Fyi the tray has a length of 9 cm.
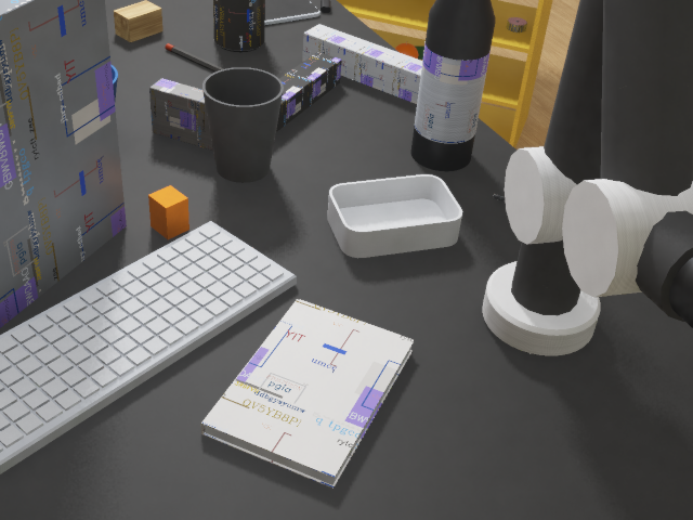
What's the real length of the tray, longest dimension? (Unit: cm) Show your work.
Physical size ≈ 9.0 cm (from the question)
There's nothing to calculate: the length is 9.0 cm.
